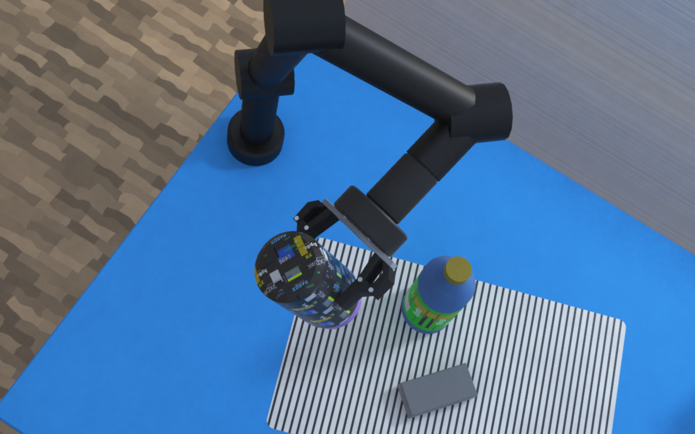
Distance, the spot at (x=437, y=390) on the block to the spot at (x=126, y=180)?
1.25 meters.
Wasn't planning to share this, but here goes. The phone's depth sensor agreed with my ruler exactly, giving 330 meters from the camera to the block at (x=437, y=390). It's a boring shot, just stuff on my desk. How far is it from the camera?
I think there's been a mix-up: it looks like 1.242 meters, not 330 meters.
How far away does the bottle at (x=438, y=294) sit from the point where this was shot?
1.167 meters.
